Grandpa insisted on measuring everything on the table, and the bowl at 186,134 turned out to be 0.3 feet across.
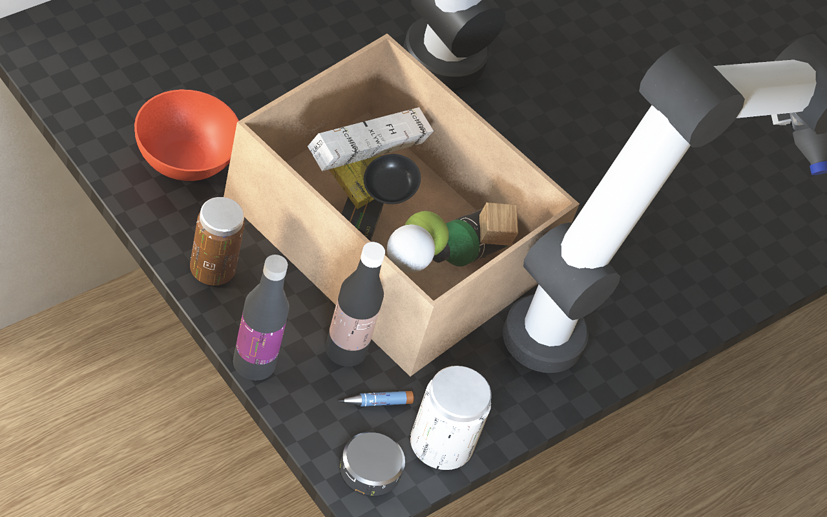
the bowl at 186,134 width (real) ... 0.3 feet
